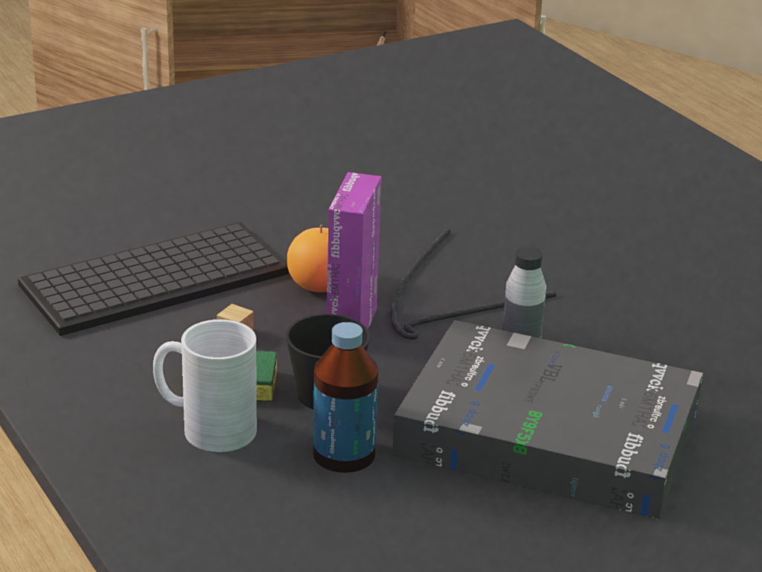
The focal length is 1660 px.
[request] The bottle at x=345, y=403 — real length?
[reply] Approx. 0.16 meters
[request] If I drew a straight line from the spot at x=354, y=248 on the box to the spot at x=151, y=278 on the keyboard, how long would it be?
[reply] Approx. 0.3 meters
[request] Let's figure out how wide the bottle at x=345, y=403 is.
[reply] Approx. 0.06 meters
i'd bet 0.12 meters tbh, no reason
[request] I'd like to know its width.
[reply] Approx. 0.06 meters
